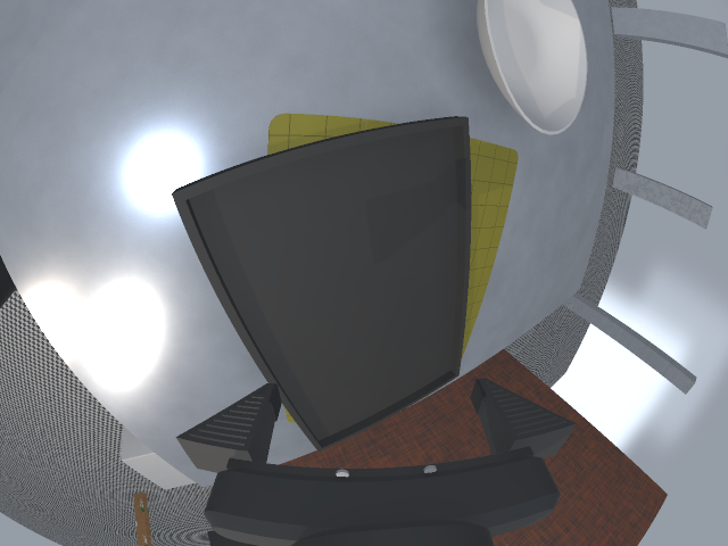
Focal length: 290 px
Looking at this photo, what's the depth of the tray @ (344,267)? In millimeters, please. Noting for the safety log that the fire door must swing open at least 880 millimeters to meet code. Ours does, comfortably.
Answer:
211 millimeters, roughly.
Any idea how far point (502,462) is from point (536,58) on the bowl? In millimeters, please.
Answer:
Roughly 327 millimeters in a straight line.
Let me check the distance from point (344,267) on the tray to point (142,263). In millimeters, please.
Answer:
I get 139 millimeters.
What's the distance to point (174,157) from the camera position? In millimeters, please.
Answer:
The depth is 130 millimeters.
